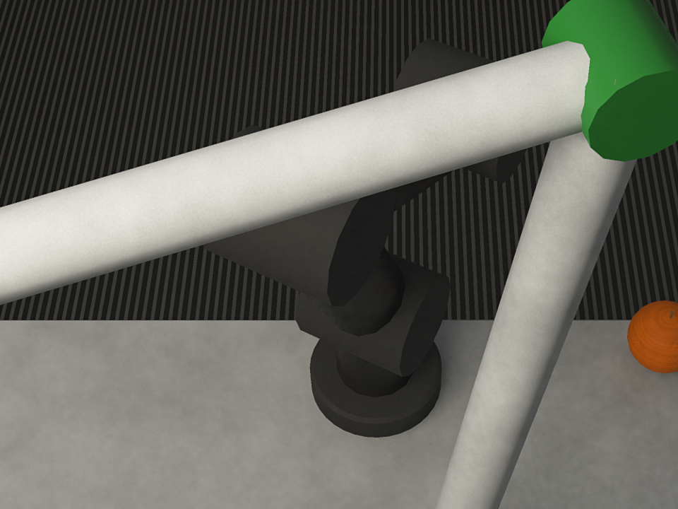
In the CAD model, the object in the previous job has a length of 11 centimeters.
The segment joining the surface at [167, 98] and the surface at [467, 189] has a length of 75 centimeters.
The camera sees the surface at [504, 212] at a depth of 261.2 centimeters.
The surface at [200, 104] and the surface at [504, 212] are 76.5 centimeters apart.
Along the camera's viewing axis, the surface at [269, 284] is 251.9 centimeters out.
